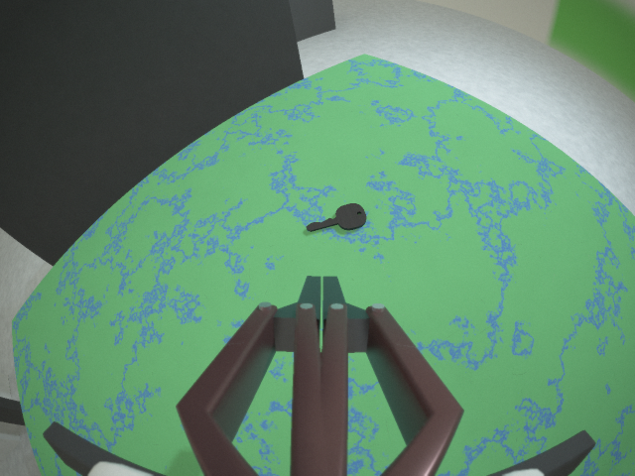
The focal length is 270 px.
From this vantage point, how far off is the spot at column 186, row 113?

536 millimetres.

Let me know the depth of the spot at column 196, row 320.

217 millimetres.

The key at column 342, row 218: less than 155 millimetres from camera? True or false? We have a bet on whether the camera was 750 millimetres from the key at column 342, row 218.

False.

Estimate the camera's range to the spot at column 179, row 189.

308 millimetres.

